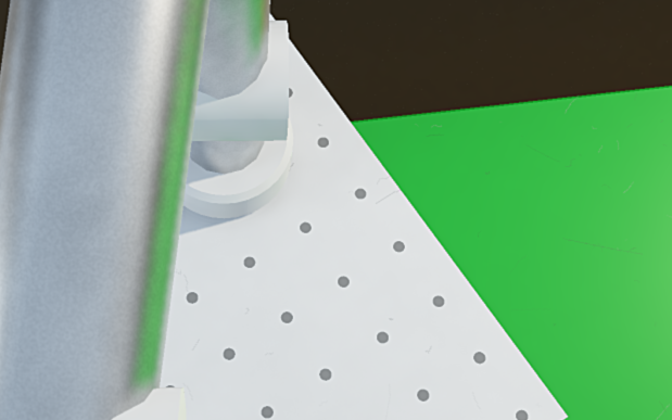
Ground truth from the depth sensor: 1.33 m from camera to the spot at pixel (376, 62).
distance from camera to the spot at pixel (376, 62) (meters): 1.33
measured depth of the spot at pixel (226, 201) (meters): 0.74
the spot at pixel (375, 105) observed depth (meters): 1.45
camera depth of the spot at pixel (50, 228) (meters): 0.28
